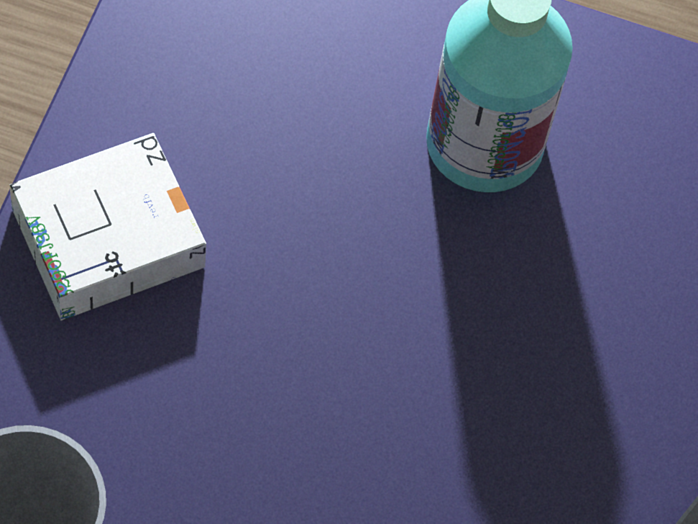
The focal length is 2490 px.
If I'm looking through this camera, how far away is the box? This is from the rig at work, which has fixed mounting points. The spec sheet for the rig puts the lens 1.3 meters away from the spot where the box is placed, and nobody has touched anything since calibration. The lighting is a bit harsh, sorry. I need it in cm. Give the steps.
Distance ≈ 130.0 cm, as given
There's nothing to calculate: the depth is 130.0 cm.
